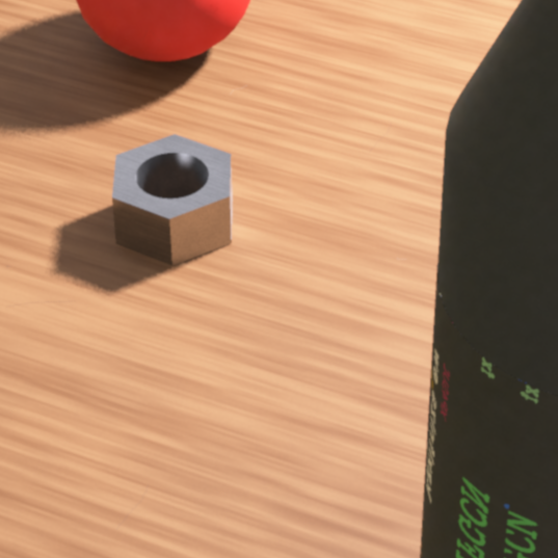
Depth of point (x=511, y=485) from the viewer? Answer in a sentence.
In camera coordinates, point (x=511, y=485) has a depth of 42 centimeters.
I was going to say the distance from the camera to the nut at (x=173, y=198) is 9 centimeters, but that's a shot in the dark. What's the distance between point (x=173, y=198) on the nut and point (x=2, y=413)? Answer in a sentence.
Measured in 3D, the distance from point (x=173, y=198) on the nut to point (x=2, y=413) is 9 centimeters.
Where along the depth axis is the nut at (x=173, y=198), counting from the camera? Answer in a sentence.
The z-distance from the camera to the nut at (x=173, y=198) is 64 centimeters.
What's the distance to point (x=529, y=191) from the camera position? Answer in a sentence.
The distance between the lens and point (x=529, y=191) is 37 centimeters.
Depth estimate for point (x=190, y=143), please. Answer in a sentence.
Relative to the camera, point (x=190, y=143) sits at a depth of 66 centimeters.
